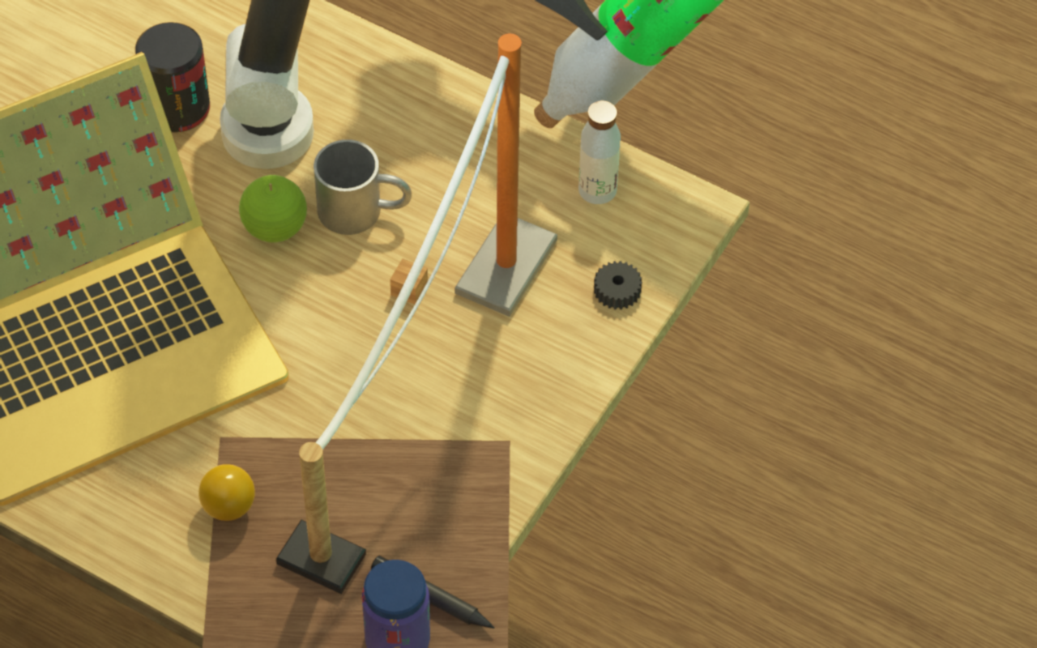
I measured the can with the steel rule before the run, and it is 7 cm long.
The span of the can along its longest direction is 7 cm.
